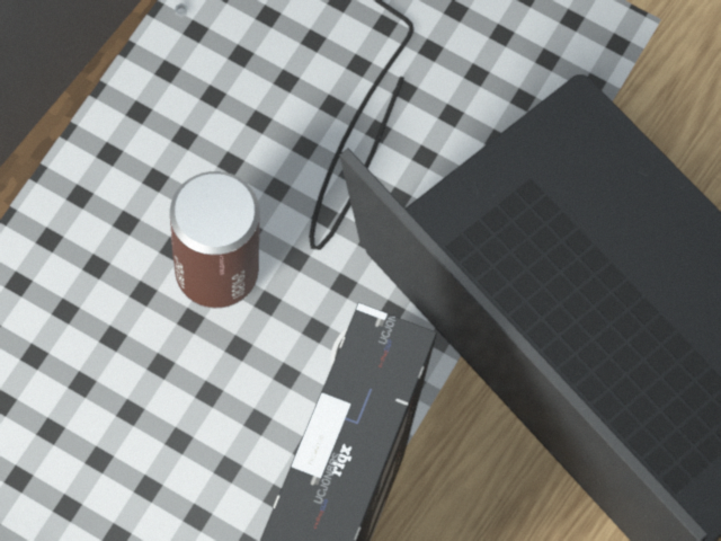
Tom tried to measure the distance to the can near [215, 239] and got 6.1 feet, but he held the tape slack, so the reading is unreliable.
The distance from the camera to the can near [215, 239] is 4.7 feet.
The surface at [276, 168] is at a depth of 5.2 feet.
